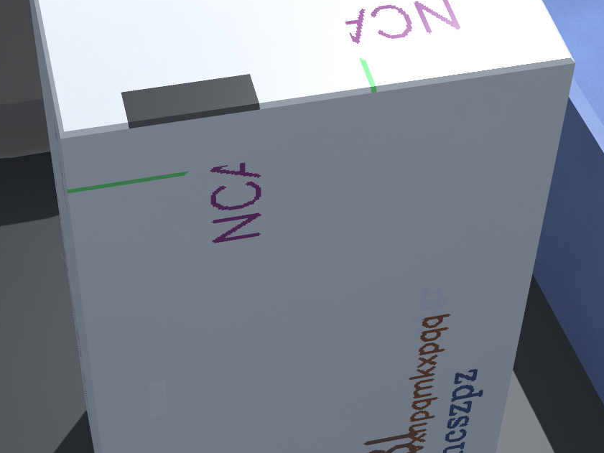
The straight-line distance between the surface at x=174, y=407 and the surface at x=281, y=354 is 2.7 cm.
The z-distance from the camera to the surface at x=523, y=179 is 30.5 cm.
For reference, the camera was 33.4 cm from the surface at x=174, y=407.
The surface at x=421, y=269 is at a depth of 31.9 cm.
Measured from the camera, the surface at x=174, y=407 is 33.4 cm away.
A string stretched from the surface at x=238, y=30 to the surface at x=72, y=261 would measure 7.1 cm.
